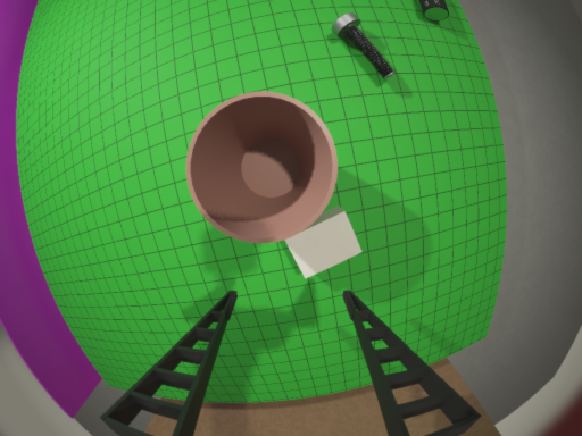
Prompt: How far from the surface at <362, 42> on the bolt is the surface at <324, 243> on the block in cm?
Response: 19.4 cm

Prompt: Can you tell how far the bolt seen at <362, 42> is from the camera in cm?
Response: 17.1 cm

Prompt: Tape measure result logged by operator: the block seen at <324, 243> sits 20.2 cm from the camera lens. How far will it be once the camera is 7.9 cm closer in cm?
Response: 12.3 cm

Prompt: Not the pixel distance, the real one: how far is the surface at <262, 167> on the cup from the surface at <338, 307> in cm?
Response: 17.2 cm

